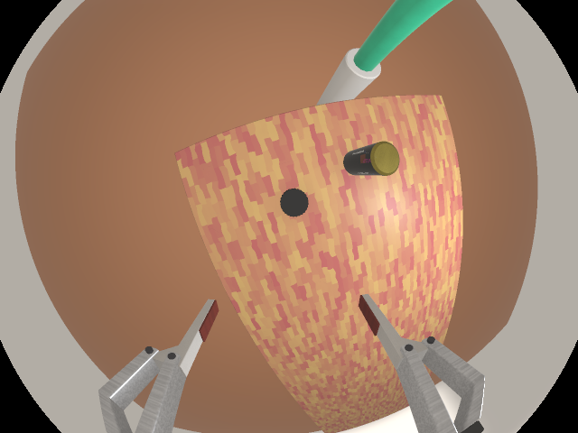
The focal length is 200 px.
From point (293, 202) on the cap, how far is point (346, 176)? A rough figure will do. 12 cm
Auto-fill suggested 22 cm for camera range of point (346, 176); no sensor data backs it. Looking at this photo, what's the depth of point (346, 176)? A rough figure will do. 39 cm
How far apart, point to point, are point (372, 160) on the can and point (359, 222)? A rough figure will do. 19 cm
